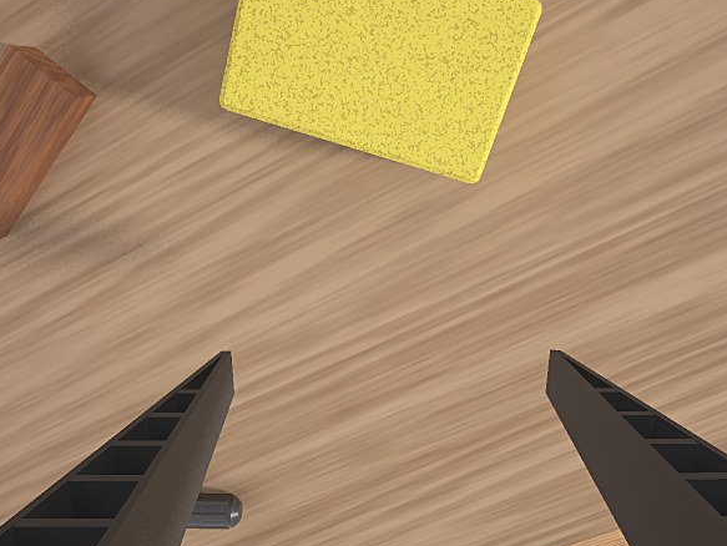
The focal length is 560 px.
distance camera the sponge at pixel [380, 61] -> About 7.1in
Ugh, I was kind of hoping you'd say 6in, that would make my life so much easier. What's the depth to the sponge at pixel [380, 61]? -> About 7.1in
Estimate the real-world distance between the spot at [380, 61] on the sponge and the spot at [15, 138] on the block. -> About 5.6in
